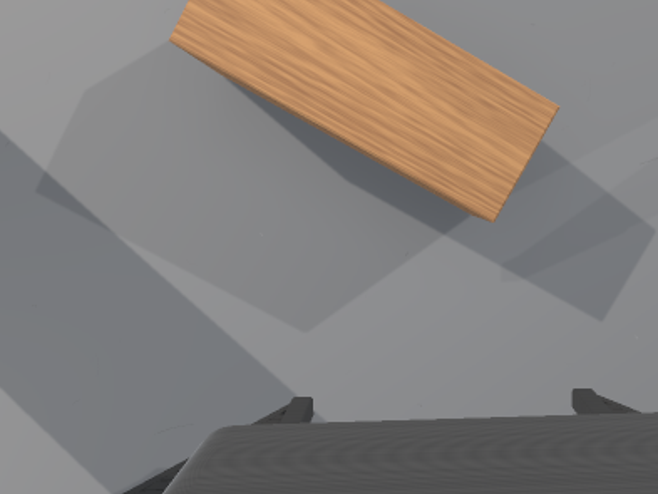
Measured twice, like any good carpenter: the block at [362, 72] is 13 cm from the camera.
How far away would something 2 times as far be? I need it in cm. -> 26 cm
